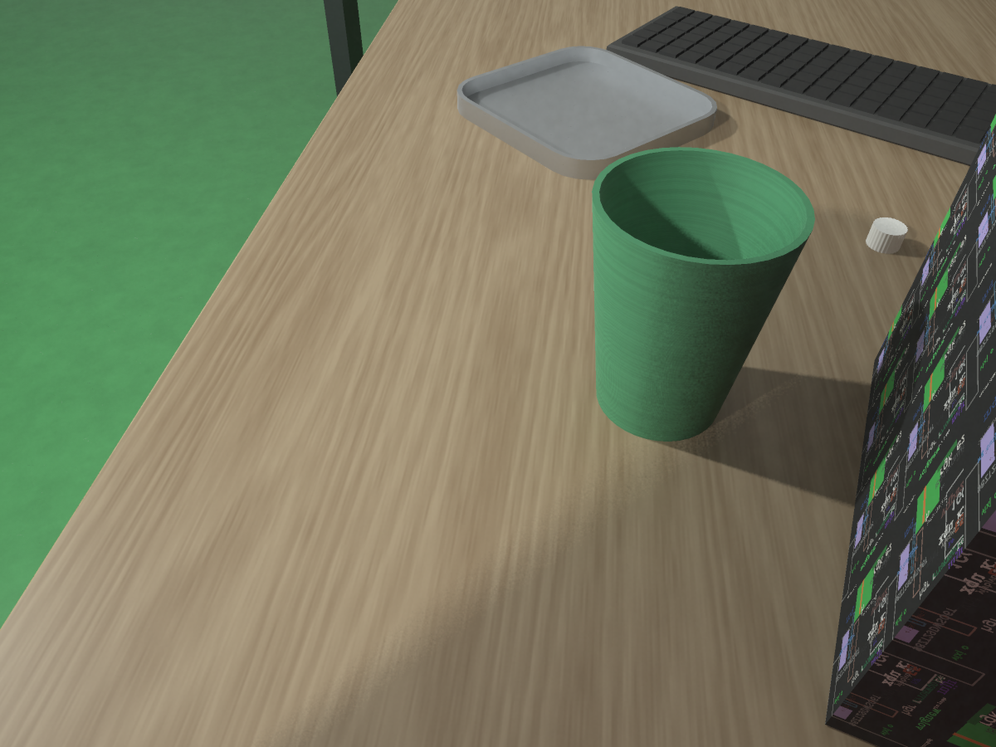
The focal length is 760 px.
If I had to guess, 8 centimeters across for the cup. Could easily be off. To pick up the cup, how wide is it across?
7.8 centimeters
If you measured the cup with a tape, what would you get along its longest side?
12.9 centimeters
